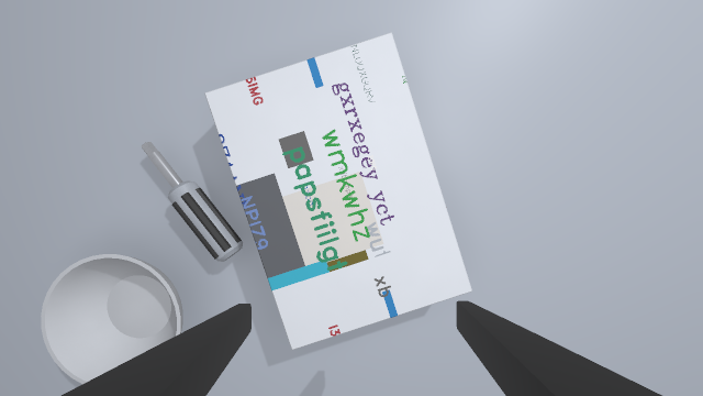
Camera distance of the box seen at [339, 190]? 20.5 cm
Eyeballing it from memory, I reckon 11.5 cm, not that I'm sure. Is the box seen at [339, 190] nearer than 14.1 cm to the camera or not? no
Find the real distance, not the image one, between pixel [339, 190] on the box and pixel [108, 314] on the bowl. 22.6 cm
